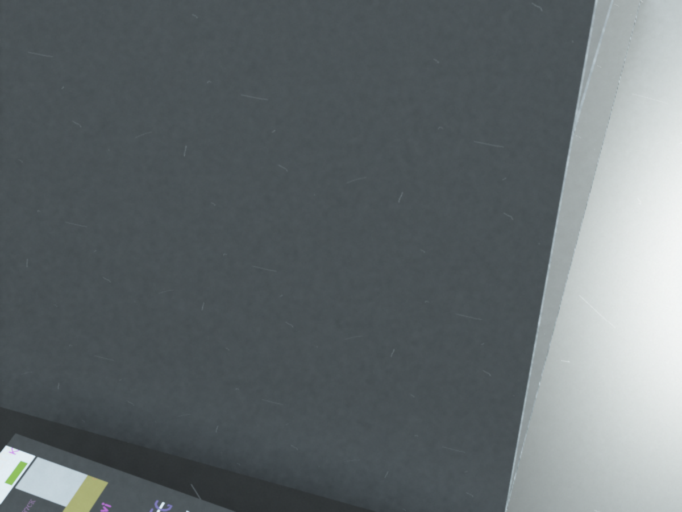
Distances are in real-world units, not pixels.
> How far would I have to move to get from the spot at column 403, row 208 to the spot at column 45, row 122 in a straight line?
About 4.2 inches
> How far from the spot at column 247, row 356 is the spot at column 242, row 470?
About 2.5 inches
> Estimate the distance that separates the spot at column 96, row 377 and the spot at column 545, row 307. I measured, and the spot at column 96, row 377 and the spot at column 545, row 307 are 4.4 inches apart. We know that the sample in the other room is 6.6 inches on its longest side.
4.4 inches
